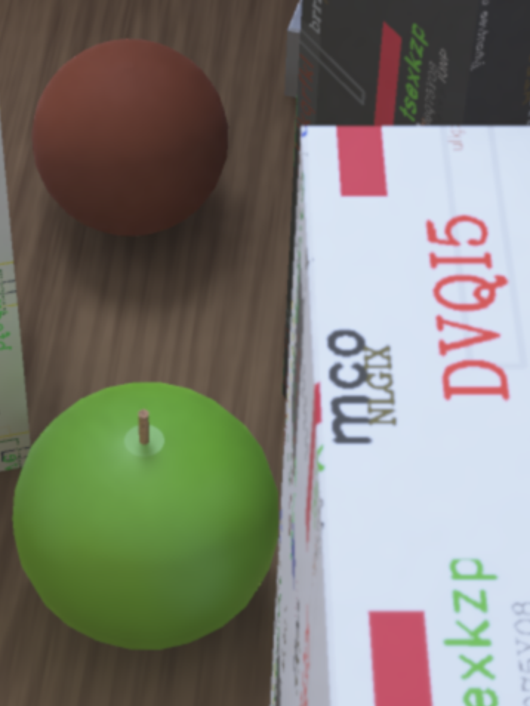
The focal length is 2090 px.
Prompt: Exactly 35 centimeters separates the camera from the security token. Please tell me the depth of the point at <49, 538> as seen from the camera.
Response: 48.9 centimeters

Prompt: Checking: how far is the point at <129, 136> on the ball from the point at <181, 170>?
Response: 1.8 centimeters

